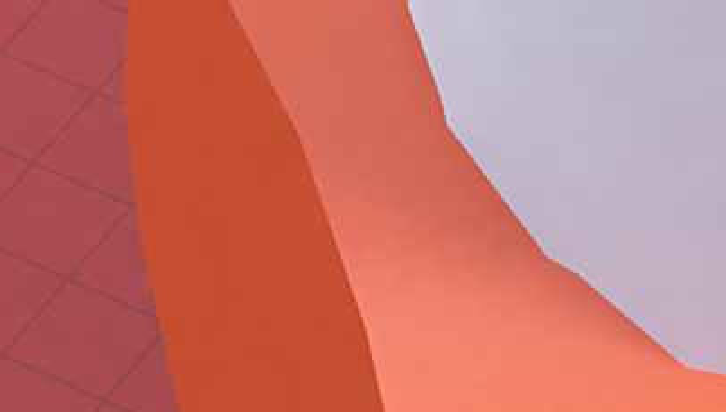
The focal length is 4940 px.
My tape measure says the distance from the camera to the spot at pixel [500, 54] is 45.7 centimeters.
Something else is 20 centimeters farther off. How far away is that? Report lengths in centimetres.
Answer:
65.7
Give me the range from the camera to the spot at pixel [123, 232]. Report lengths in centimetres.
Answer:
80
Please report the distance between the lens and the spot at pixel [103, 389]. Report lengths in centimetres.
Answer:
77.5
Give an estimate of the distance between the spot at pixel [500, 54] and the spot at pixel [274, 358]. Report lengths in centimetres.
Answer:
6
